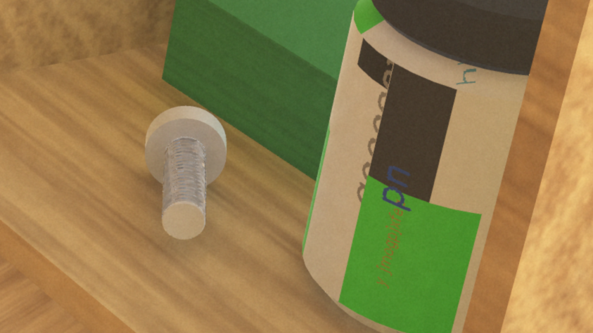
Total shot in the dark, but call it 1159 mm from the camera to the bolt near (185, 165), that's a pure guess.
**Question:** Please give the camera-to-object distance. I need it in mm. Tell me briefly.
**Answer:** The distance from the camera to the bolt near (185, 165) is 630 mm.

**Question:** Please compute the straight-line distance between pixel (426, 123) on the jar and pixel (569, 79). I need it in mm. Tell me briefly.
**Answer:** Taking depth into account, pixel (426, 123) on the jar and pixel (569, 79) are 115 mm apart.

